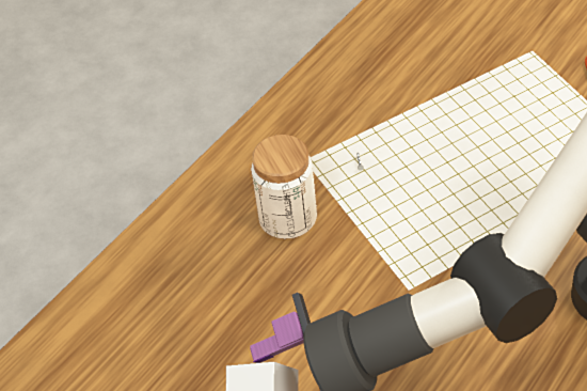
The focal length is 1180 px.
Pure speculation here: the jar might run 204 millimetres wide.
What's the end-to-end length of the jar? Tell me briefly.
It's about 114 millimetres long.
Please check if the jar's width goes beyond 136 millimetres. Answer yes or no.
no
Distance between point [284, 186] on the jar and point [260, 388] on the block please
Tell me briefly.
My estimate is 310 millimetres.
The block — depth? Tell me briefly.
The camera is 934 millimetres from the block.
